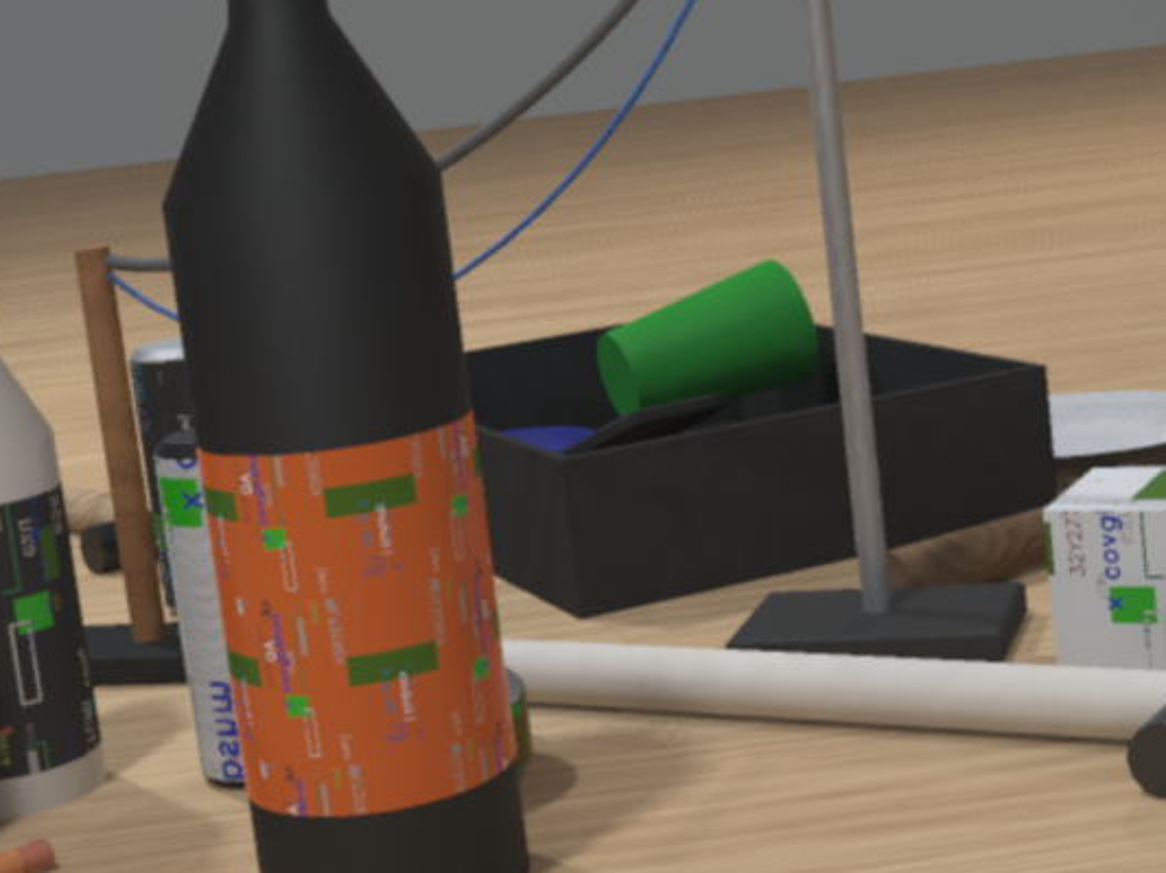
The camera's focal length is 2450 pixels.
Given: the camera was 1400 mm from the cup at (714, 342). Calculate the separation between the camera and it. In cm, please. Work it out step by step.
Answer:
Distance from the camera ~ 140.0 cm (from the question)
There's nothing to calculate: the depth is 140.0 cm.
